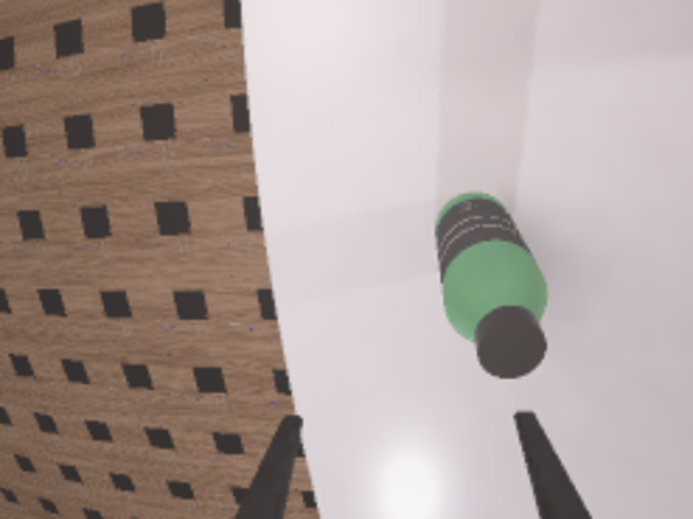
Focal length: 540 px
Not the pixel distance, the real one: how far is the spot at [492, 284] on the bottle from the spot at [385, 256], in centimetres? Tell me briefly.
That's roughly 14.2 cm.
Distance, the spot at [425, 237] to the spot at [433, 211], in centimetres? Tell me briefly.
That's roughly 1.9 cm.
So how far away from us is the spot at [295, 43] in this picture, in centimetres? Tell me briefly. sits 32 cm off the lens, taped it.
The camera is 32 cm from the spot at [295, 43].
